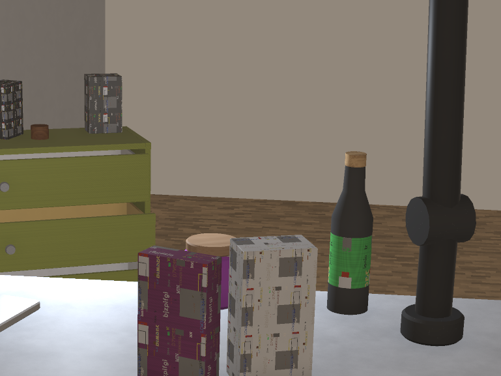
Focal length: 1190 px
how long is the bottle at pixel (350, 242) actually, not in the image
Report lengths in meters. 0.24 meters.
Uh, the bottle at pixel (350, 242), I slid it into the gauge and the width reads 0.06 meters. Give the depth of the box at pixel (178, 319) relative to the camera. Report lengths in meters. 1.45 meters.
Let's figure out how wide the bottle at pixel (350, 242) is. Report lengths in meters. 0.06 meters.
